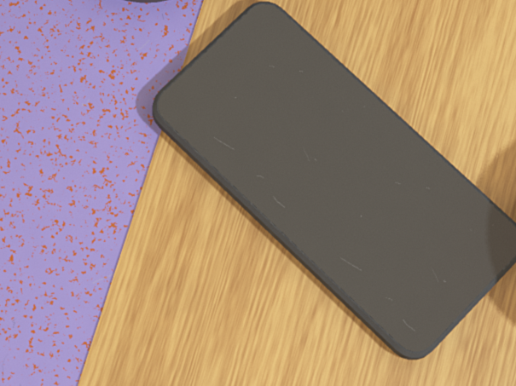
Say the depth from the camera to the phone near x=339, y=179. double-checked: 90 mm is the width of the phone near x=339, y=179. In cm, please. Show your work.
True size ≈ 9.0 cm (given)
Edge pixels: (277, 240), (398, 114)
Size in the image = √((398 − 277)² + (240 − 114)²) = 175 px
Focal length ≈ 1700 px
Depth = focal length × true size / size in the image = 1700 × 9.0 / 175 = 87.4 cm
